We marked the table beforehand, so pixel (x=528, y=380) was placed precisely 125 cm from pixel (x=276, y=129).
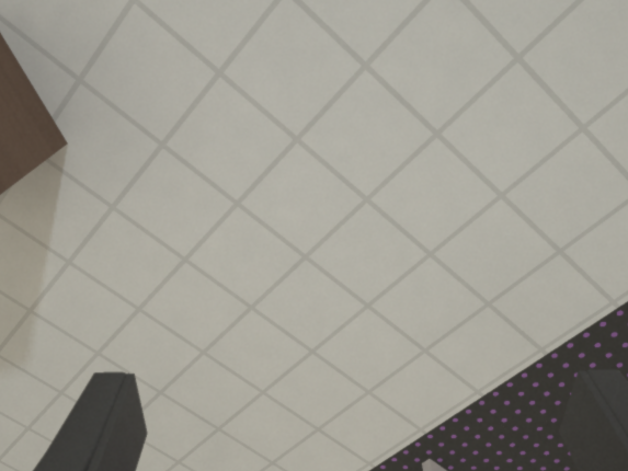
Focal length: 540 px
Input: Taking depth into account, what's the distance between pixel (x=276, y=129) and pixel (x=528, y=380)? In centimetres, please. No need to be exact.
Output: 125 cm
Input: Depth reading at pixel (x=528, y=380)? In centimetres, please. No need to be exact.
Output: approximately 124 cm
